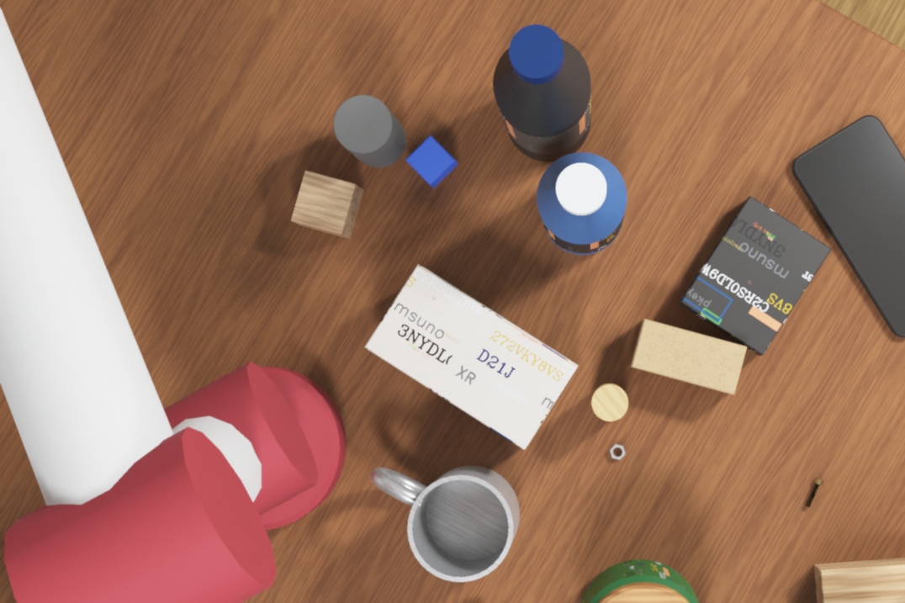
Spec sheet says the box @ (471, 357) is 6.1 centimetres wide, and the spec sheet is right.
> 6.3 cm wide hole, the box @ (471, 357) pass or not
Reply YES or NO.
YES
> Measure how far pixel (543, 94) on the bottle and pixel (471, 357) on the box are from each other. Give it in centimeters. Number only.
18.5
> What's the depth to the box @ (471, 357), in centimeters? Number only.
91.3
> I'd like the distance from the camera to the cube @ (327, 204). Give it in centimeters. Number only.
95.8
